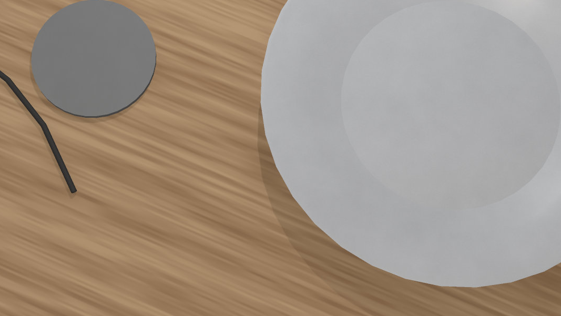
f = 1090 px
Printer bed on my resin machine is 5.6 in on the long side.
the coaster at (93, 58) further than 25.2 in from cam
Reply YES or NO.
YES.

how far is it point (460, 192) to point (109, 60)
Between point (460, 192) and point (109, 60), the distance is 10.3 in.

